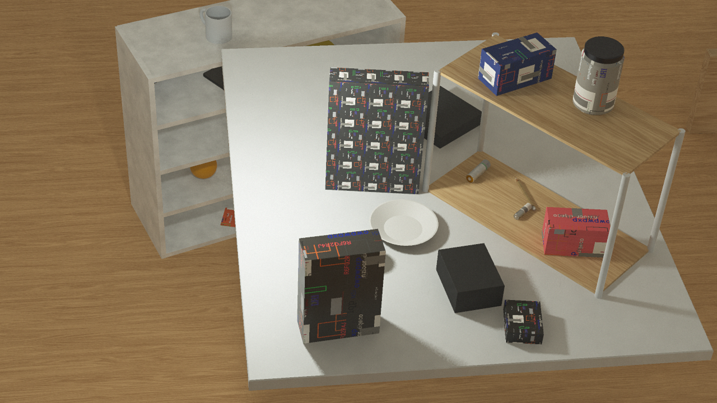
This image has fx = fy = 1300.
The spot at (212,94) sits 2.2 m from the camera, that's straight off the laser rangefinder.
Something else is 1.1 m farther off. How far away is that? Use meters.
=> 3.3 m.
